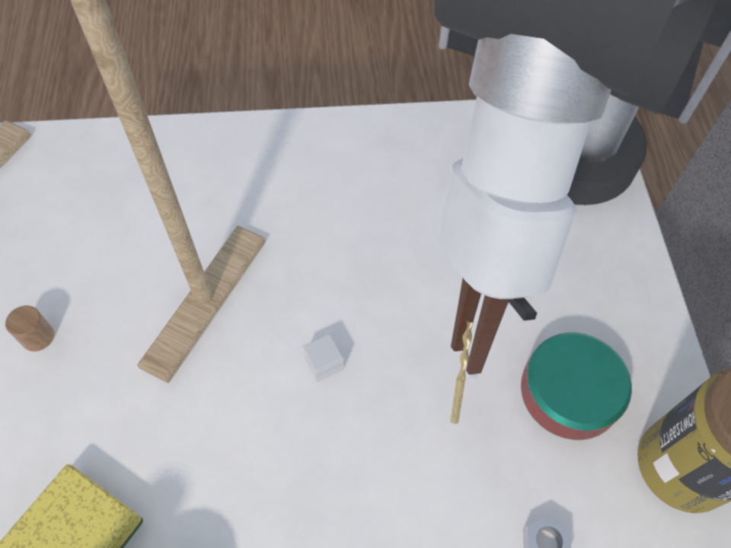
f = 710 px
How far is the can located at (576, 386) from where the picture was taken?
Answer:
about 57.3 cm
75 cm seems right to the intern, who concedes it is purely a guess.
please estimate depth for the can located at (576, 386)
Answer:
about 57.3 cm
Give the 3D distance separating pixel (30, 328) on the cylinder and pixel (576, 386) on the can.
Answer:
about 45.1 cm
